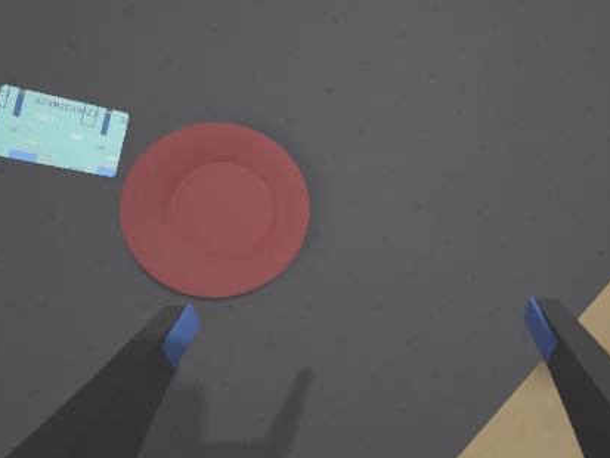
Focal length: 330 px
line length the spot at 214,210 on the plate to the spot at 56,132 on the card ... 13cm.
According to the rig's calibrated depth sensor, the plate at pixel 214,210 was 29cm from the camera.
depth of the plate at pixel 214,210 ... 29cm.
